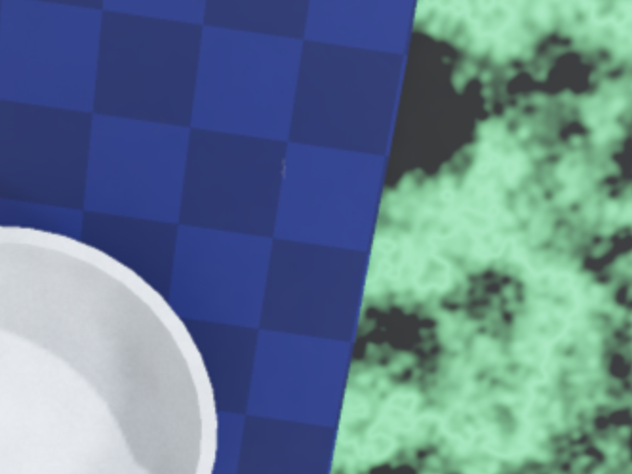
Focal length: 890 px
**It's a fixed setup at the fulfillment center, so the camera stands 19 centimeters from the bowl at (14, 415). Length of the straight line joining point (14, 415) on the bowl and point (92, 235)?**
4 centimeters

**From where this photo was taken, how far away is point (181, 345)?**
17 centimeters

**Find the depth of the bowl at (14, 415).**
19 centimeters

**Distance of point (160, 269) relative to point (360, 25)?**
7 centimeters

